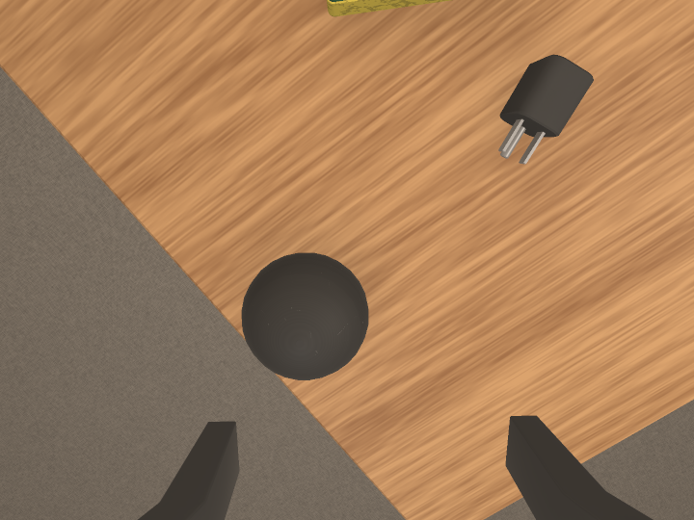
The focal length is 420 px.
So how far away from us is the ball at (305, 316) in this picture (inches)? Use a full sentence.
Measured from the camera, the ball at (305, 316) is 7.5 inches away.
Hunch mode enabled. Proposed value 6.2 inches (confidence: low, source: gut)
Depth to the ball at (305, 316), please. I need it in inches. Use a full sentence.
The depth at the ball at (305, 316) is 7.5 inches.
